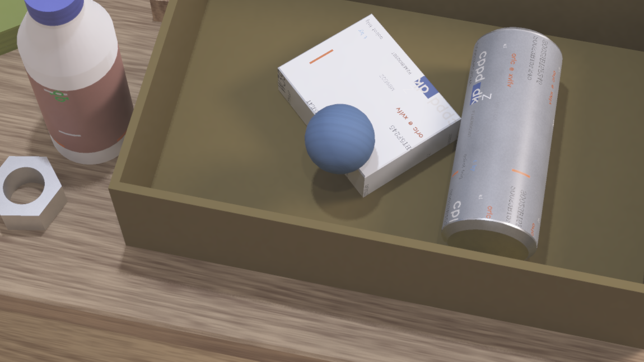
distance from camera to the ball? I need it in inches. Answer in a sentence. The z-distance from the camera to the ball is 27.1in.
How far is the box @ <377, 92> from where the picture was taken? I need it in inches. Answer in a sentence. The depth of the box @ <377, 92> is 29.4in.
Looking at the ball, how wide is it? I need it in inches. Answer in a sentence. Measured across, the ball comes to 1.5in.
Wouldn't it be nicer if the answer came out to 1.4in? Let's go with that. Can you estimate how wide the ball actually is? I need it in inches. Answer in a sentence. The ball measures 1.5in across.
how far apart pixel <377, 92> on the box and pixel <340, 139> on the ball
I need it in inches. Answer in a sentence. Taking depth into account, pixel <377, 92> on the box and pixel <340, 139> on the ball are 2.7in apart.
